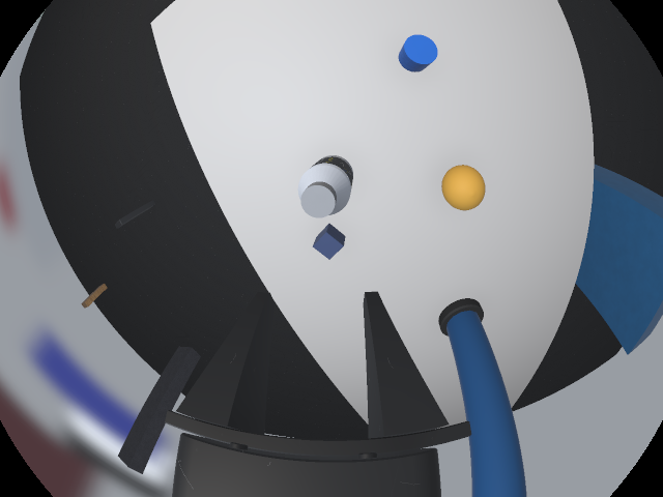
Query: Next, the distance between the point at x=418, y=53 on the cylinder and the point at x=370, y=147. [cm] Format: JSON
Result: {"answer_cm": 13}
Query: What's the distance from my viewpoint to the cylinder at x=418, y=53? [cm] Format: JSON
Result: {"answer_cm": 17}
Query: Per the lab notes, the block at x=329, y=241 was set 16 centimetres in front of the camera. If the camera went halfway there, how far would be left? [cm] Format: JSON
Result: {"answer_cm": 8}
